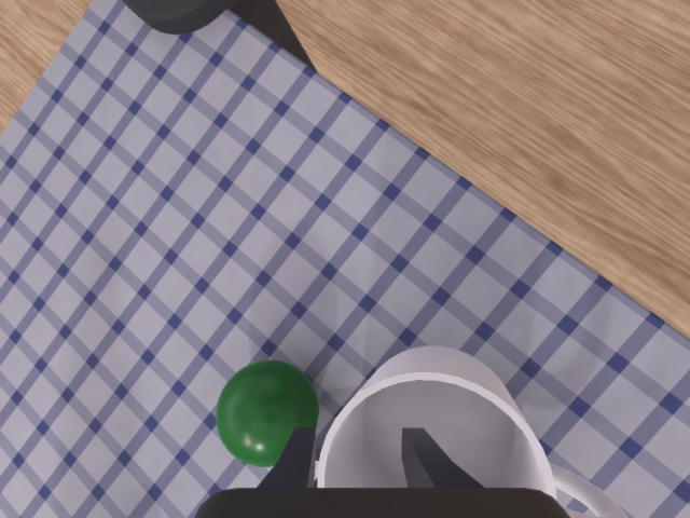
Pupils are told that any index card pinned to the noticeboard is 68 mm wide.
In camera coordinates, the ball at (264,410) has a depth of 222 mm.
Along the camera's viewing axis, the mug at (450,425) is 250 mm out.
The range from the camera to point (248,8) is 323 mm.
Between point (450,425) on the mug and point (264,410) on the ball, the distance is 105 mm.
